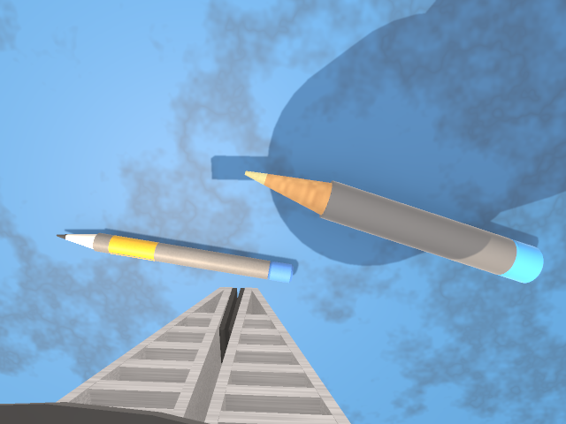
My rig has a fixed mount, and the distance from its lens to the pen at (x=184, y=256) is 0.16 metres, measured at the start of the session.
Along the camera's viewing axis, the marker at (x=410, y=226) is 0.14 metres out.
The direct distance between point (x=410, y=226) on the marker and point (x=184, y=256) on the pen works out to 0.1 metres.
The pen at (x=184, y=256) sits 0.16 metres from the camera.
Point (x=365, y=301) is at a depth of 0.17 metres.
